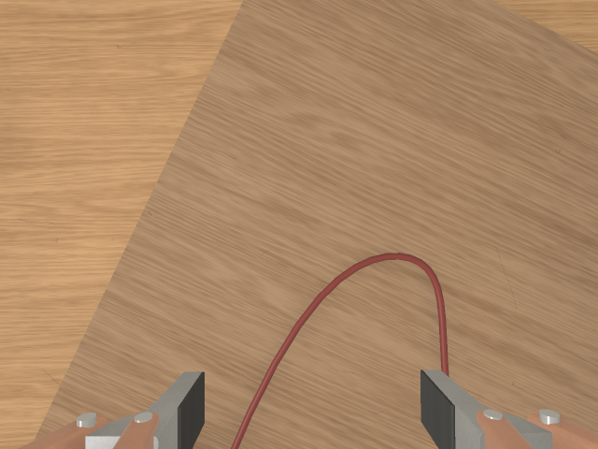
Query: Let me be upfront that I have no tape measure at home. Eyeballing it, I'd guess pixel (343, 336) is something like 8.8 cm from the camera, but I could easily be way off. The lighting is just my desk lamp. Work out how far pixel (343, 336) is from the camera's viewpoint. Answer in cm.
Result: 24 cm
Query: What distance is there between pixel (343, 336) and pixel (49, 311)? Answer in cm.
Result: 19.1 cm
